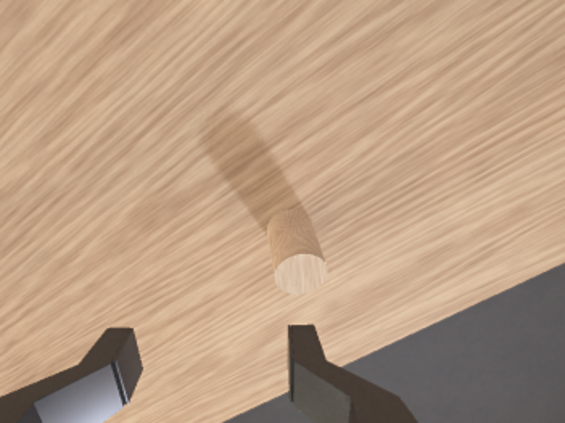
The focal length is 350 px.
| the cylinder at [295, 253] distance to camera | 18.9 centimeters |
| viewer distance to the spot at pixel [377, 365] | 159 centimeters |
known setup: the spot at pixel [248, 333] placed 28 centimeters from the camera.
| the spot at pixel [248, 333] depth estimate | 28 centimeters |
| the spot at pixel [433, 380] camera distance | 169 centimeters |
